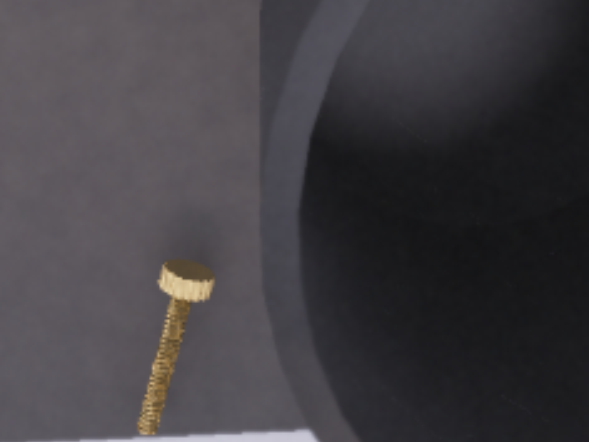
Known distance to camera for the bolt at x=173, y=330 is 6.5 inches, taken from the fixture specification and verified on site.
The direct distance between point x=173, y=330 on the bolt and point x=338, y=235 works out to 1.9 inches.
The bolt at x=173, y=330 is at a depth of 6.5 inches.
